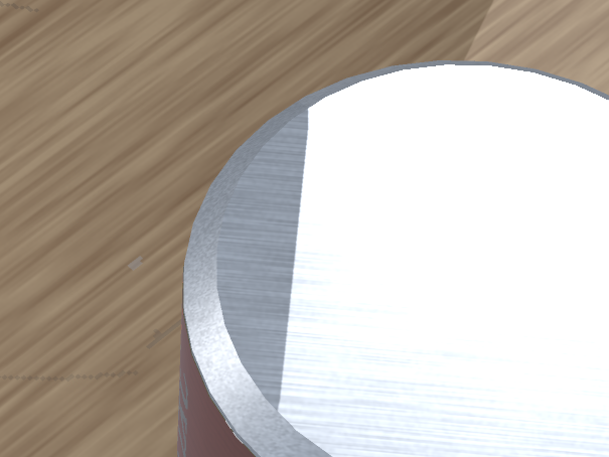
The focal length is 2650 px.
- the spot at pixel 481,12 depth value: 0.498 metres
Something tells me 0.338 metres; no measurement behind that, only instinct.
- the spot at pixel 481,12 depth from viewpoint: 0.498 metres
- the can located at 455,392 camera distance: 0.319 metres
